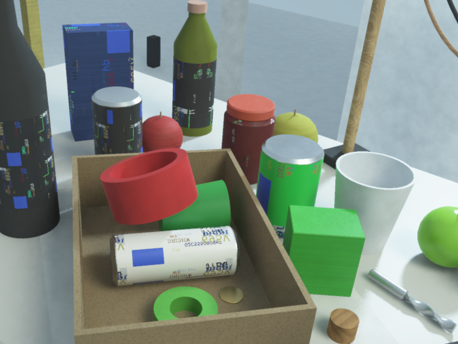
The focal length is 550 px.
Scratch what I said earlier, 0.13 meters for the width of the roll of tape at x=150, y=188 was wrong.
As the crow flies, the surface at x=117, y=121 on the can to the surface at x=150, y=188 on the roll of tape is 0.19 meters.
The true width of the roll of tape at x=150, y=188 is 0.09 meters.
